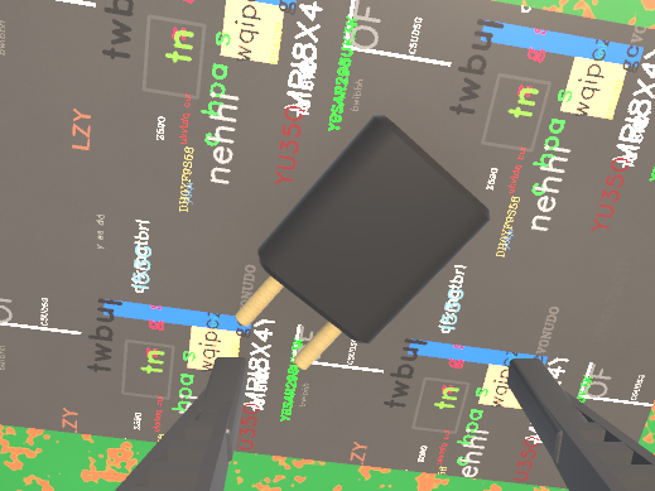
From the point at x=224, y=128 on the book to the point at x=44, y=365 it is 80 mm.
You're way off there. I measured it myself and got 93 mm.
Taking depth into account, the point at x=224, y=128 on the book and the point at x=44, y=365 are 93 mm apart.
